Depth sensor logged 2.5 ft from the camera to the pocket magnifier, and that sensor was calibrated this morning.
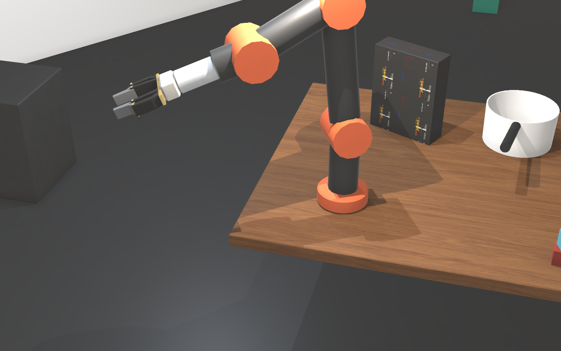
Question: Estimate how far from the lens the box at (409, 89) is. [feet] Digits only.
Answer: 6.4

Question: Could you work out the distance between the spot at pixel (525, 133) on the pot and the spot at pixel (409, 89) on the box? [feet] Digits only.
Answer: 0.9

